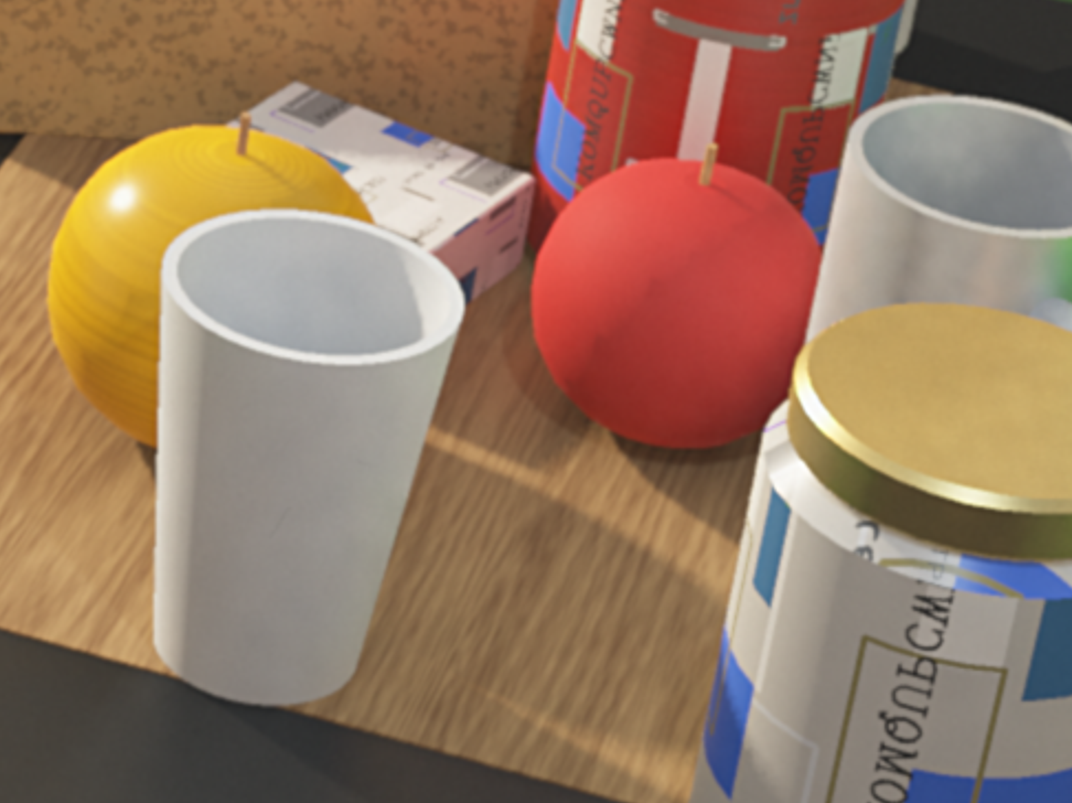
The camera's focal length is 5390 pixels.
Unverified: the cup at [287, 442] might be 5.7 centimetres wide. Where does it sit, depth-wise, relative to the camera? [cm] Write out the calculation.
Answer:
Physical size ≈ 5.6 cm
Edges: (160, 454), (418, 460)
Apparent size = √((418 - 160)² + (460 - 454)²) = 258 px
Depth = focal length × physical size / apparent size = 5390 × 5.6 / 258 = 117.0 cm
